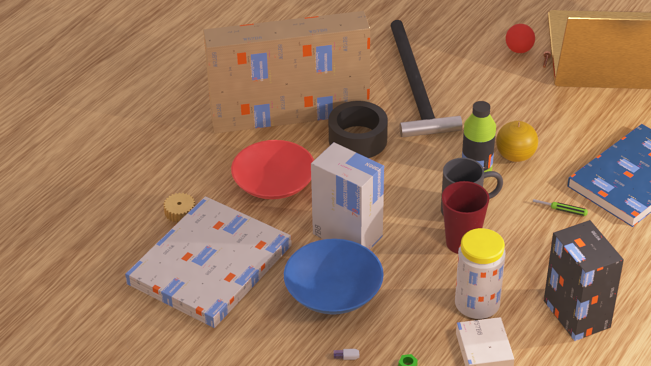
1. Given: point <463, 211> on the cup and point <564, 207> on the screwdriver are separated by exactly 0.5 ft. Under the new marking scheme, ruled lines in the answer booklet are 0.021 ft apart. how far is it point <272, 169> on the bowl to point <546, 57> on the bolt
approximately 1.6 ft
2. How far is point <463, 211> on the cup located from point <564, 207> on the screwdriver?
0.5 ft
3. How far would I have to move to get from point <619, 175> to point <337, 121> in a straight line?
approximately 1.4 ft
